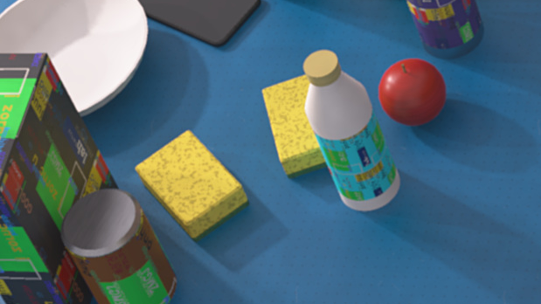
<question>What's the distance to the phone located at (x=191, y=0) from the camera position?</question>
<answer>2.43 m.</answer>
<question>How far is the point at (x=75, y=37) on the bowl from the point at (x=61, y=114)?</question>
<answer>0.29 m.</answer>
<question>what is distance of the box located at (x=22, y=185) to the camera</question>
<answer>2.1 m.</answer>
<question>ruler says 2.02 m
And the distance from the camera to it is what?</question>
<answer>2.02 m.</answer>
